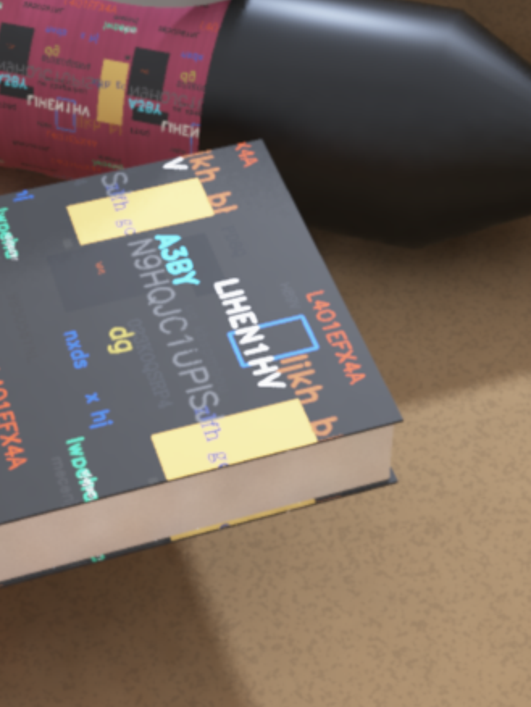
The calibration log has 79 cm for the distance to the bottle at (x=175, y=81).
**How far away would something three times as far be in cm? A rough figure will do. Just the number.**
237

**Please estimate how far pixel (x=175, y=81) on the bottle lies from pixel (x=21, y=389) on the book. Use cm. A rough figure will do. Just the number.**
23

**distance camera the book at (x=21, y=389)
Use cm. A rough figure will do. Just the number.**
61

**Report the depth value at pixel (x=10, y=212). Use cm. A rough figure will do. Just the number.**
67

